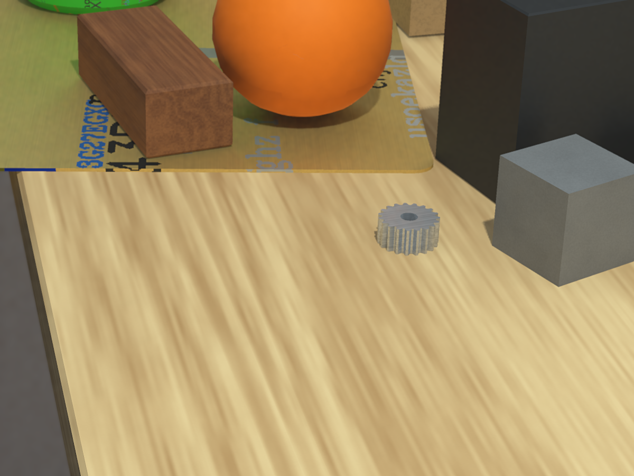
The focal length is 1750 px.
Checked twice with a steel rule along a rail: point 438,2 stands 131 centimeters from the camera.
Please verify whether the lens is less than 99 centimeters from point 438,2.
nope
